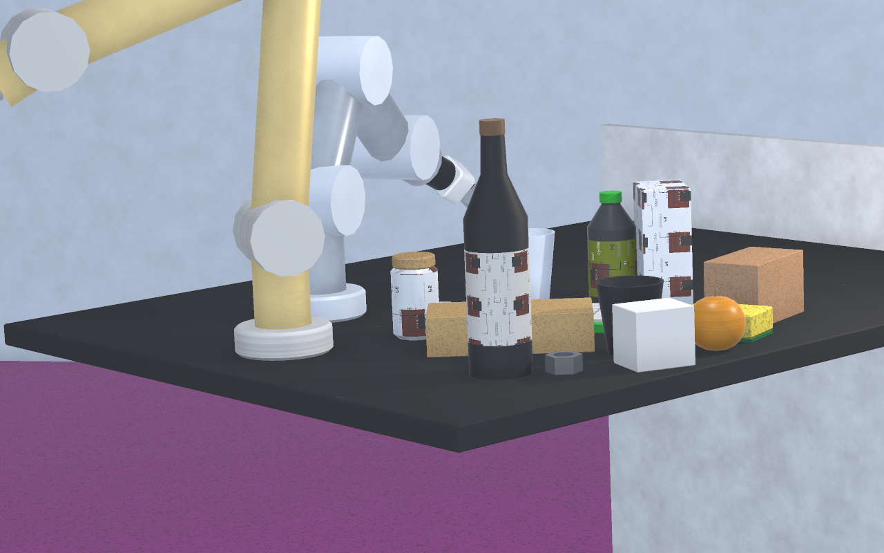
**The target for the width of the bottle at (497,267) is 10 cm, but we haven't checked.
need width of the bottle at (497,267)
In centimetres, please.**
7 centimeters

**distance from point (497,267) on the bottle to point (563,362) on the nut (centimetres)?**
14 centimeters

